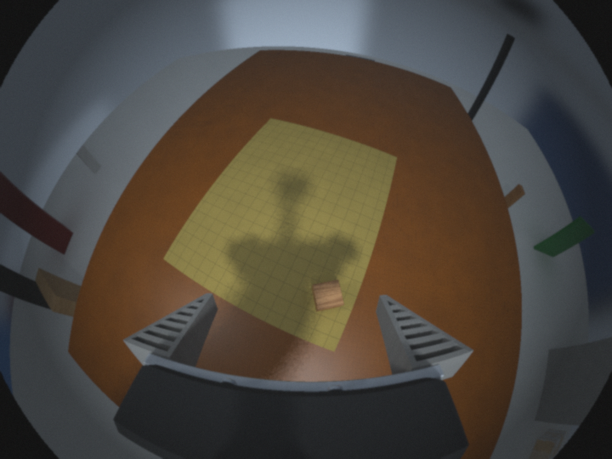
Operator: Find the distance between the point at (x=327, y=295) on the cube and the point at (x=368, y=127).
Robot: That's roughly 45.4 cm.
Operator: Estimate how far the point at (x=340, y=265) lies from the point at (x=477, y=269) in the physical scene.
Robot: Just about 30.8 cm.
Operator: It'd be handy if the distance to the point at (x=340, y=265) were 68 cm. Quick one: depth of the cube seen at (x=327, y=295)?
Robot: 28.4 cm, roughly.
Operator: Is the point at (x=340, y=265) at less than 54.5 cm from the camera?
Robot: Yes
